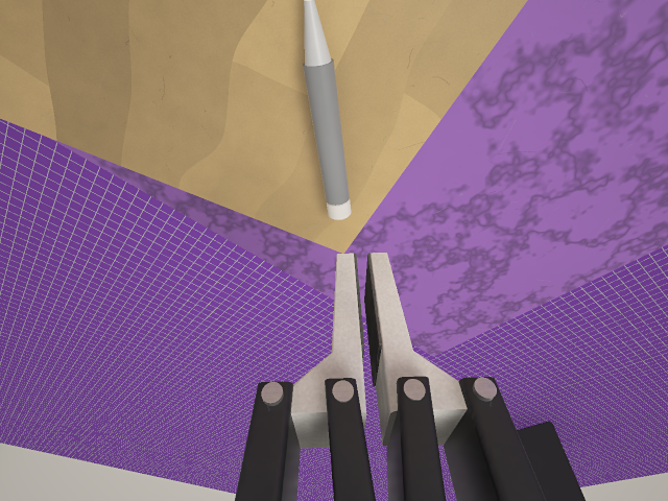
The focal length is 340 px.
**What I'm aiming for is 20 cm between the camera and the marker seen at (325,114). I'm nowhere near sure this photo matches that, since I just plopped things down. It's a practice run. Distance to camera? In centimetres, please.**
roughly 17 cm

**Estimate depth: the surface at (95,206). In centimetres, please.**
roughly 120 cm

